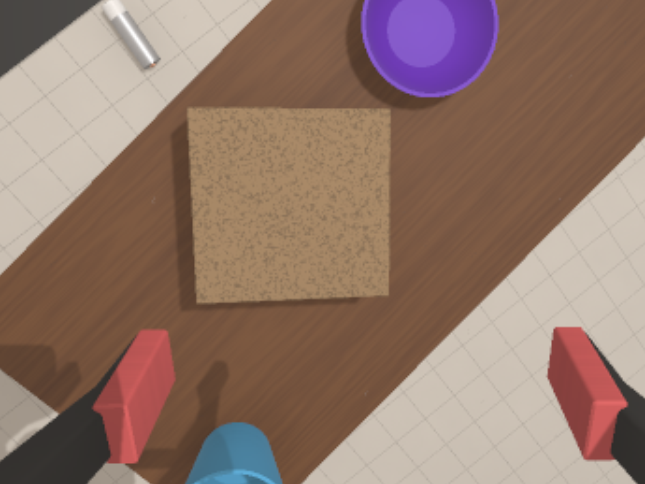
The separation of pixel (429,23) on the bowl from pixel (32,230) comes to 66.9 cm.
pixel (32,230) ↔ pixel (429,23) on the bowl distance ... 66.9 cm
